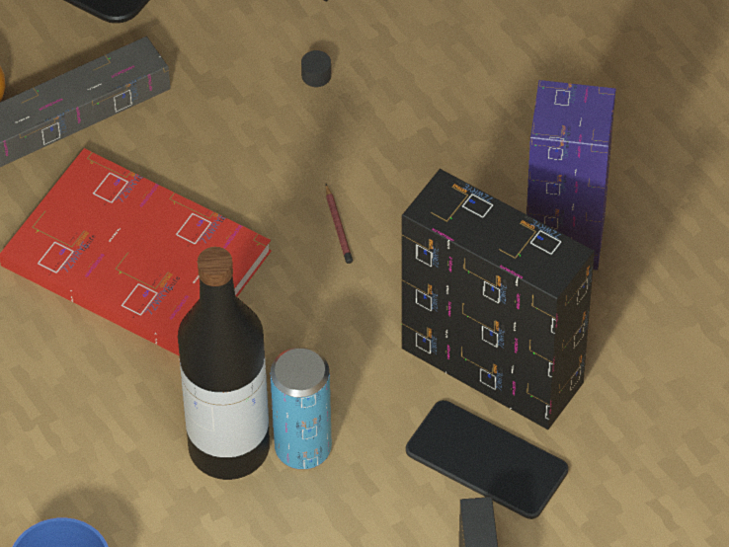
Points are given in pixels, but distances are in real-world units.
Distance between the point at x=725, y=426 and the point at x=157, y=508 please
Estimated: 0.53m.
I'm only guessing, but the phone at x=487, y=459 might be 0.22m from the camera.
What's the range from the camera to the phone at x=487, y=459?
Depth: 3.17m.
